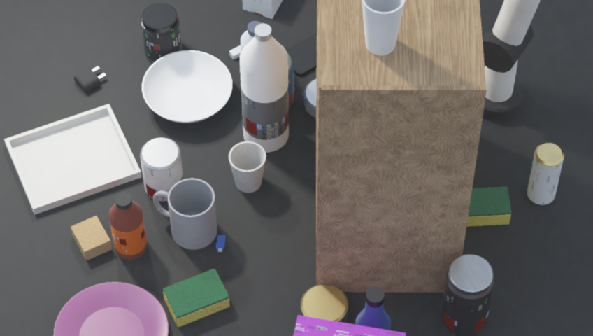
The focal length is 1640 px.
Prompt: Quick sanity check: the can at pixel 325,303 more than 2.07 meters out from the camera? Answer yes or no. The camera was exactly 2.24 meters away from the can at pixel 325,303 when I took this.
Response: yes

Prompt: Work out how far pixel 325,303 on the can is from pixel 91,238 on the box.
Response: 0.35 meters

